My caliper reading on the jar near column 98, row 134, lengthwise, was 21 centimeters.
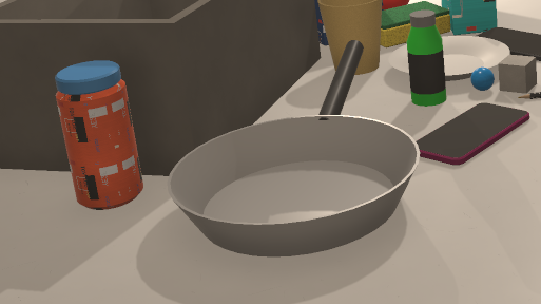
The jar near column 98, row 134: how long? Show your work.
Real size ≈ 21.0 cm (given)
Answer: 21.0 cm
